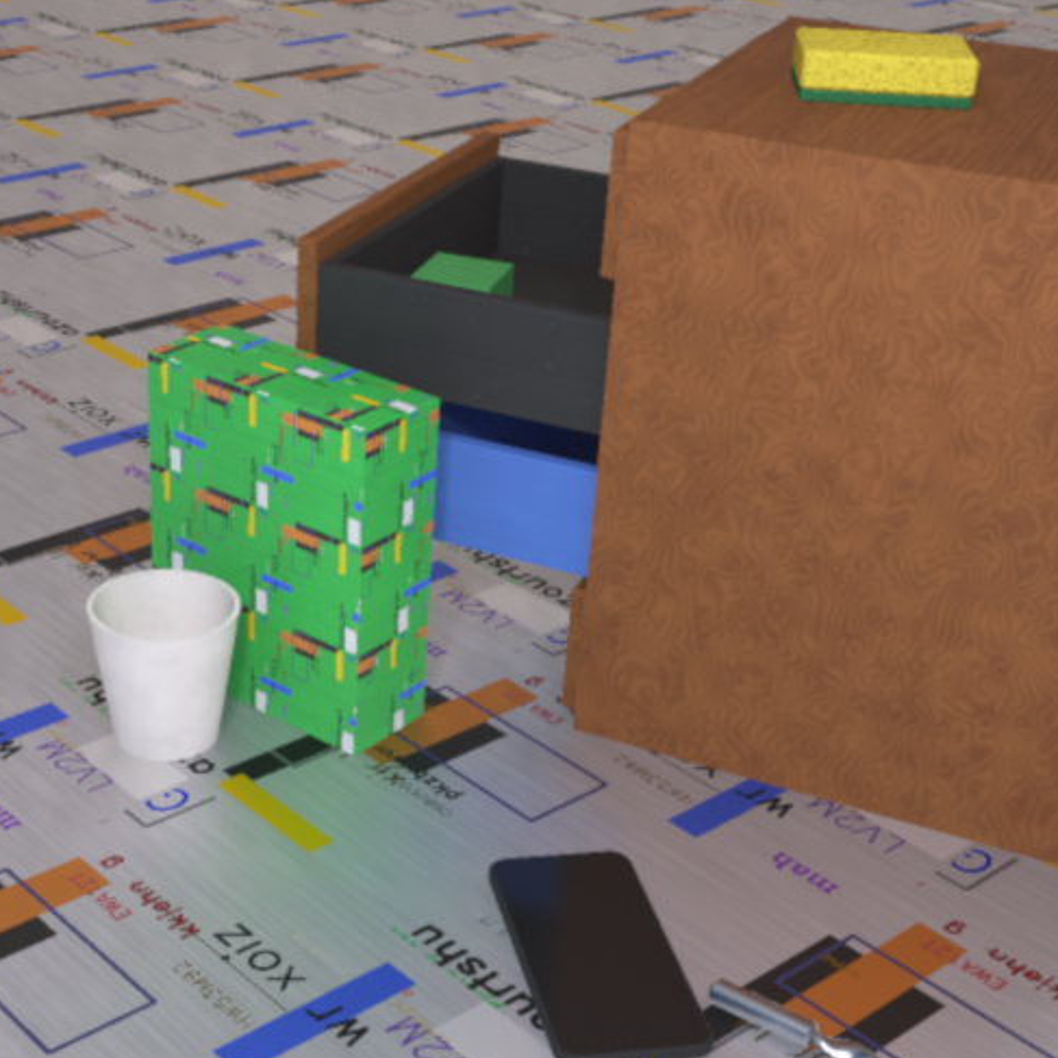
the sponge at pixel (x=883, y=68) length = 9.1 centimeters
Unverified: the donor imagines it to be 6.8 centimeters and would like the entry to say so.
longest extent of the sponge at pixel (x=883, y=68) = 9.1 centimeters
